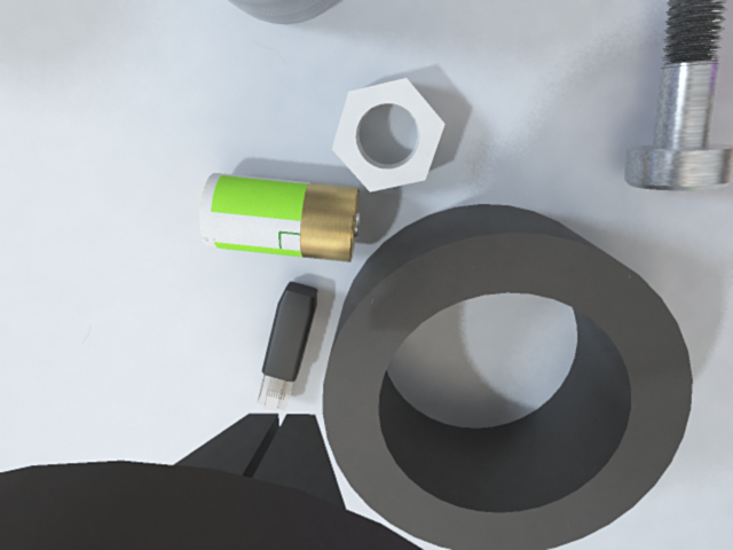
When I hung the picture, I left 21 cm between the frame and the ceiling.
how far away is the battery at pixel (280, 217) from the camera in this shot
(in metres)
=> Approximately 0.167 m
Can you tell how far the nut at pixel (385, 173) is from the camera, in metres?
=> Approximately 0.169 m
